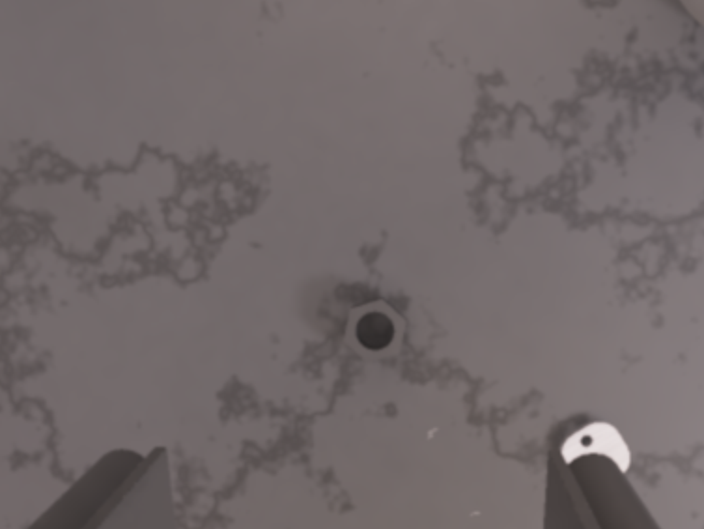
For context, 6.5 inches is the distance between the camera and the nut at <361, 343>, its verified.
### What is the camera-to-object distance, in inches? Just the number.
6.5

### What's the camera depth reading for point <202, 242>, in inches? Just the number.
6.9

